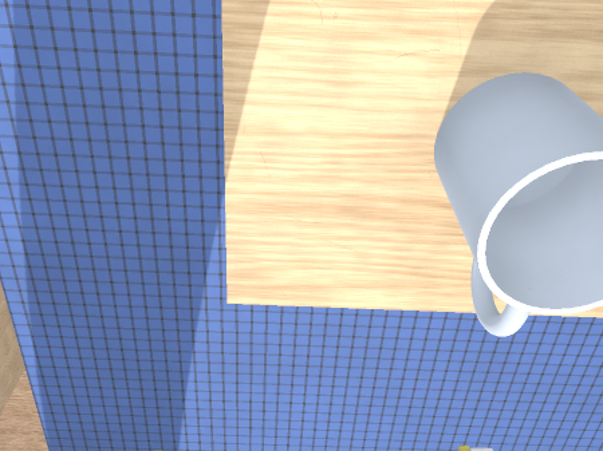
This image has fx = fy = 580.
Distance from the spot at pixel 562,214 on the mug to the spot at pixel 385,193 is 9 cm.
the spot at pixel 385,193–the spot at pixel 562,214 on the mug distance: 9 cm
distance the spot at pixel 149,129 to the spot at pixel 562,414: 34.7 cm
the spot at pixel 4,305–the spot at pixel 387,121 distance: 82.1 cm
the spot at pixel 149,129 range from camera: 29.5 cm
